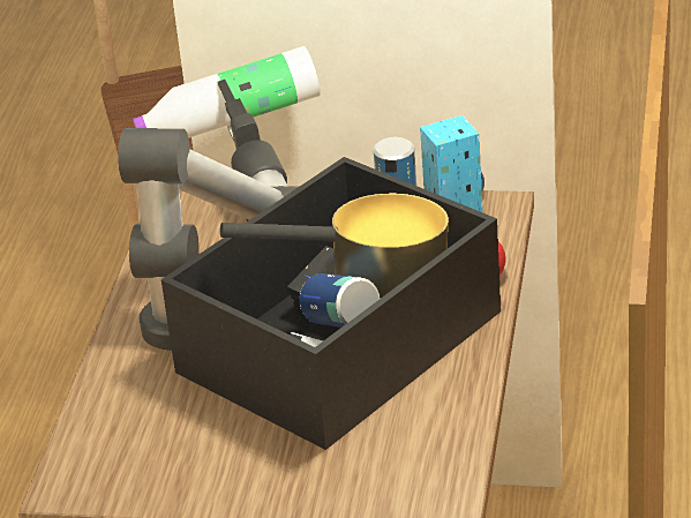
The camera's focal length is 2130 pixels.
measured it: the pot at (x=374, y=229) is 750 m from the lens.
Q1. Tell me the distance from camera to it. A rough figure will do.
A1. I think there's been a mix-up: it looks like 3.2 m, not 750 m.

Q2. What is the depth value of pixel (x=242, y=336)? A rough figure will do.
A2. 3 m

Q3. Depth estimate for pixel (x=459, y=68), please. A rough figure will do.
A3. 3.7 m

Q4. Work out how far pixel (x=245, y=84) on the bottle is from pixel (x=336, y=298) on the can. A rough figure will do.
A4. 0.7 m

